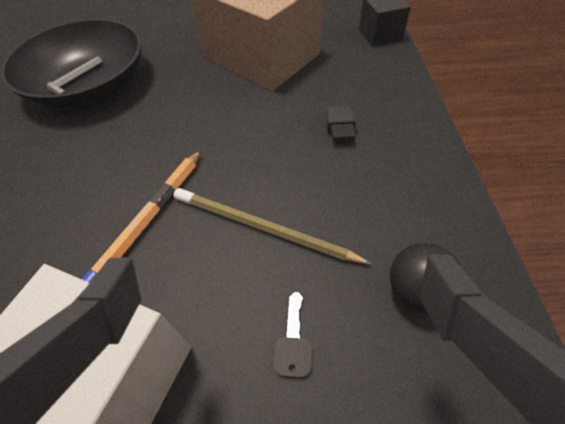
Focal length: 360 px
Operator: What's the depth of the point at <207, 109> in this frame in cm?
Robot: 32.9 cm
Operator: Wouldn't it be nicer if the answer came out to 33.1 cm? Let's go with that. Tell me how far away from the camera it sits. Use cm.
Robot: 32.9 cm
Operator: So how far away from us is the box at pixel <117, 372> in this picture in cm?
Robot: 14.8 cm
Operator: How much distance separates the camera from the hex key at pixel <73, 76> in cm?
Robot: 34.9 cm
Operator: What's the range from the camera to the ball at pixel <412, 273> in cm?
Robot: 19.3 cm
